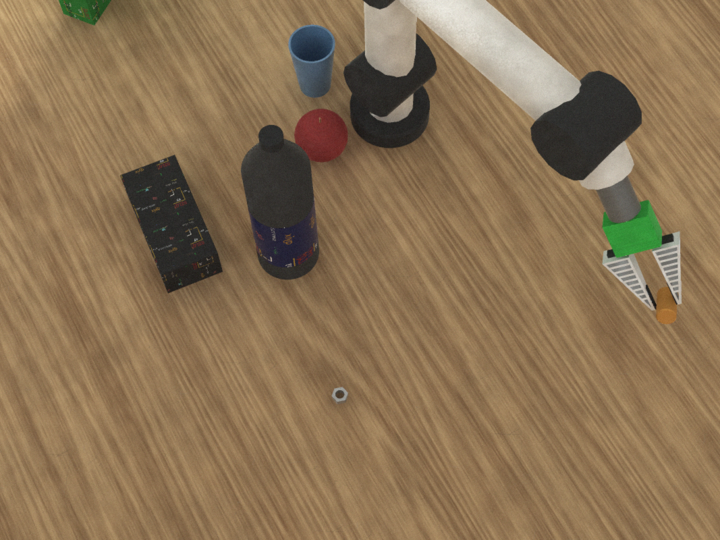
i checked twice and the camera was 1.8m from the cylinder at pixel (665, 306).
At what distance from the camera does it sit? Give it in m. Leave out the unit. 1.8
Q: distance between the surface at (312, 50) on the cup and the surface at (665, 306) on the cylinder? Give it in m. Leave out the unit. 0.7
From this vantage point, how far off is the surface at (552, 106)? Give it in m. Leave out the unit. 1.6
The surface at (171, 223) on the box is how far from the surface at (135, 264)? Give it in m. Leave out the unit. 0.1
